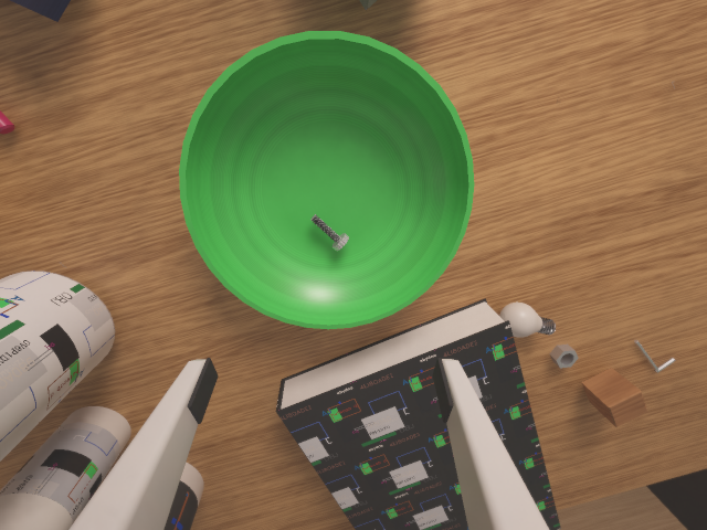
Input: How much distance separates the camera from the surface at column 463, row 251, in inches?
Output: 8.7 inches
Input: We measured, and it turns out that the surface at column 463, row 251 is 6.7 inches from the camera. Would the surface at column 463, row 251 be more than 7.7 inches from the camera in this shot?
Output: no
